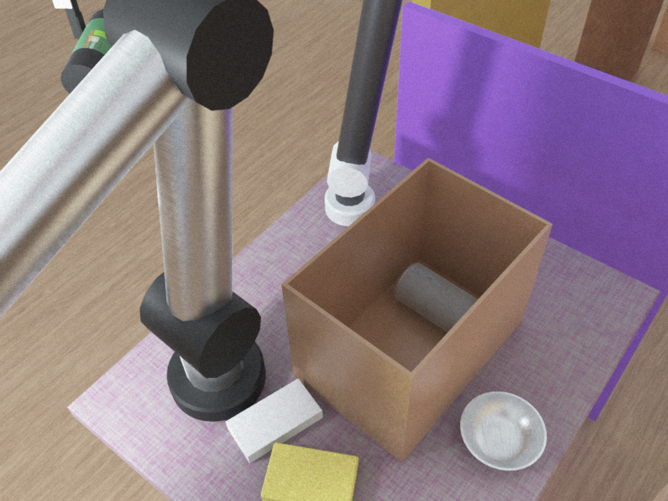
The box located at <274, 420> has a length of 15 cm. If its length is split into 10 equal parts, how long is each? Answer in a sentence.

That would be 1.5 cm.

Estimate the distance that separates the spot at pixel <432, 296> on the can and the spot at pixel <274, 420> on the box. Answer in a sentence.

I get 37 cm.

